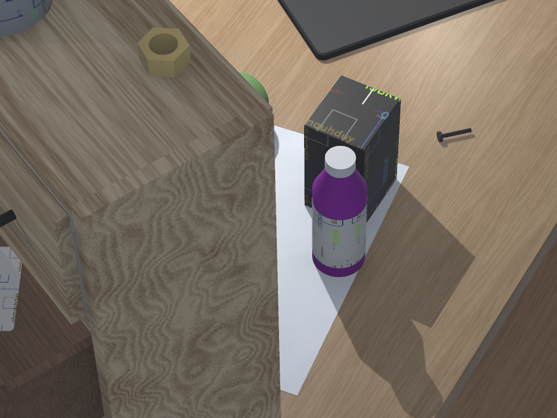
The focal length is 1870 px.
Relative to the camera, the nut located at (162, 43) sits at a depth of 1.34 m.
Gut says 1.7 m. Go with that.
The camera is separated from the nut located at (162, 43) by 1.34 m.
